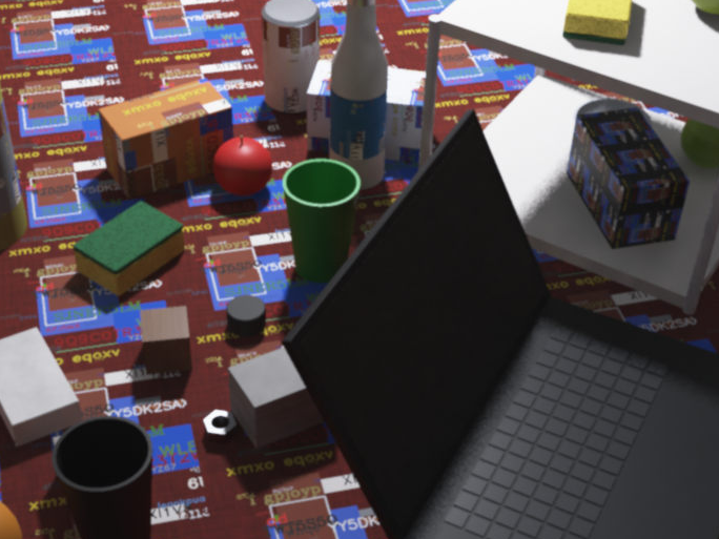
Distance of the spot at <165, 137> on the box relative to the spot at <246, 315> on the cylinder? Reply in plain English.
25.1 centimetres or so.
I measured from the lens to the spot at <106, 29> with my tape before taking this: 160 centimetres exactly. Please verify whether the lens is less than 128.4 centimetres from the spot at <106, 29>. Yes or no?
no
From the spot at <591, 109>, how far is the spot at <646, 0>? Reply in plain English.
21.5 centimetres
